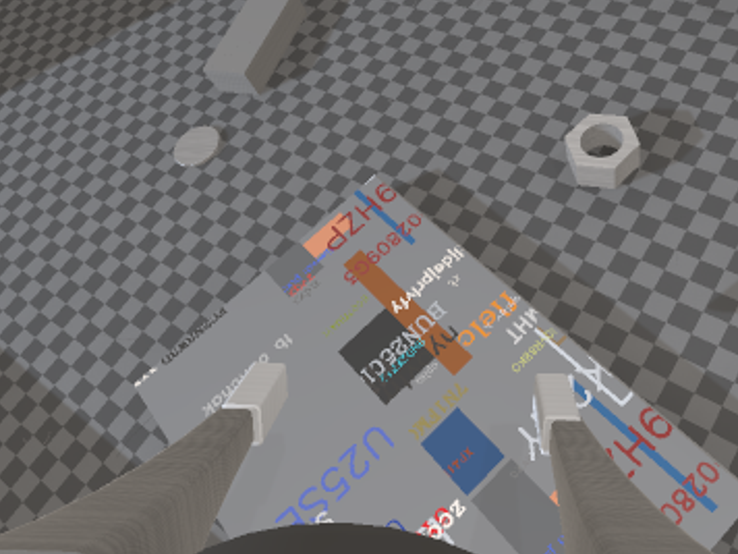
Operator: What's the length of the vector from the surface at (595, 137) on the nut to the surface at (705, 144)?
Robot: approx 4.3 centimetres
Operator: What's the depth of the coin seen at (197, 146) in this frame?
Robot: Roughly 32.7 centimetres.
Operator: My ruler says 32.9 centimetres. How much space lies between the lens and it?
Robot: Depth: 32.9 centimetres.
